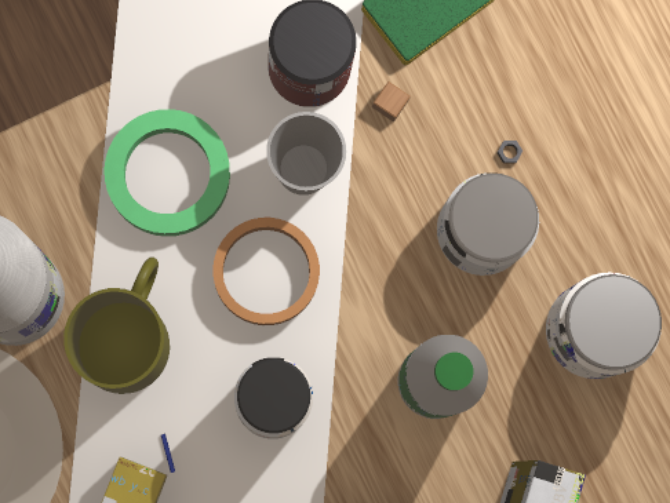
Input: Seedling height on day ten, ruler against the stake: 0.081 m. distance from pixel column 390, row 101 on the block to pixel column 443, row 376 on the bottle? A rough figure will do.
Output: 0.3 m.
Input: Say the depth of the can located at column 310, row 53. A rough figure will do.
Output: 1.7 m.
